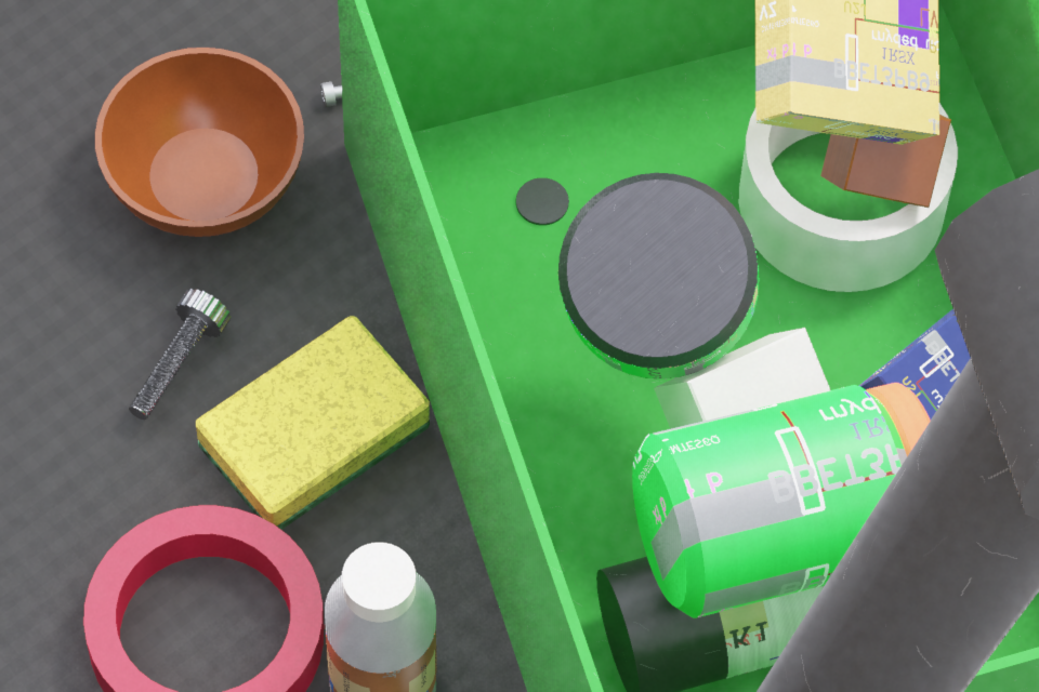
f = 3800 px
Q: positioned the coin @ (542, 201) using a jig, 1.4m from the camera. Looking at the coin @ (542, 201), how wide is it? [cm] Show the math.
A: Depth ≈ 140.0 cm (your figure)
Edges: (516, 201), (568, 201)
Apparent size = 568 - 516 = 52 px
Actual size = depth × apparent size / focal length = 140.0 × 52 / 3800 = 1.9 cm
